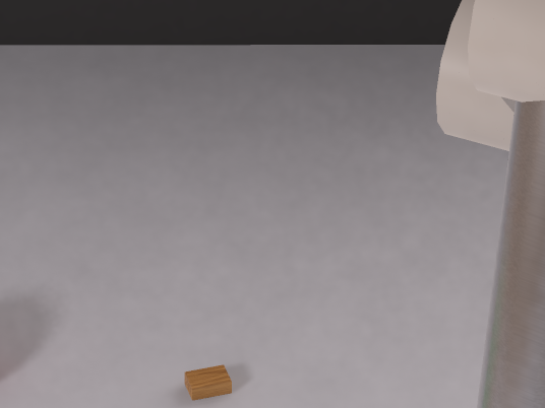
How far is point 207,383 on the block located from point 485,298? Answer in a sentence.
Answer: The straight-line distance between point 207,383 on the block and point 485,298 is 0.27 m.
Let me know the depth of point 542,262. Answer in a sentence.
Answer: Relative to the camera, point 542,262 sits at a depth of 1.69 m.
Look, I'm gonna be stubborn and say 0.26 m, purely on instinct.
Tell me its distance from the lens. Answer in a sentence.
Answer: Along the camera's viewing axis, point 542,262 is 1.69 m out.
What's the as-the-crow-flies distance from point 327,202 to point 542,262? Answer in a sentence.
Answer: The vector from point 327,202 to point 542,262 has a length of 0.91 m.
